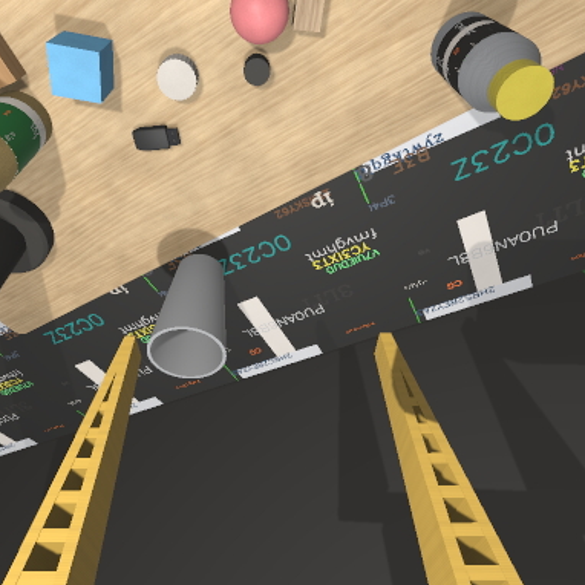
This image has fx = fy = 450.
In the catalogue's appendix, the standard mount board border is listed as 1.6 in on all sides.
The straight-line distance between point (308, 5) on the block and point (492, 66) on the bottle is 4.9 in.
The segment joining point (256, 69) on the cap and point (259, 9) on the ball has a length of 2 in.
